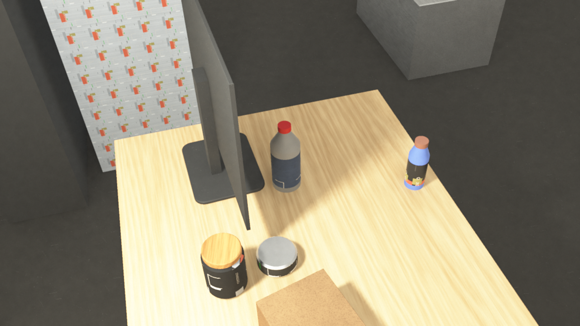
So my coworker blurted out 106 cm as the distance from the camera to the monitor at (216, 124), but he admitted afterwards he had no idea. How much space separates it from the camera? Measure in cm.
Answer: 119
